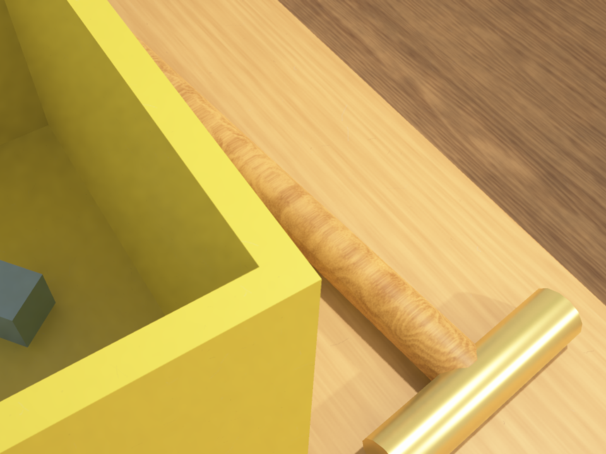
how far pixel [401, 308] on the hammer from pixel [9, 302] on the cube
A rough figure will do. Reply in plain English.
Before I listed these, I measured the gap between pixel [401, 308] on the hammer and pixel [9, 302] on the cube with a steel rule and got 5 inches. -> 5 inches, as you mentioned.
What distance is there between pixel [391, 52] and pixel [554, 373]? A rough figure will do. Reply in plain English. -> 38 inches
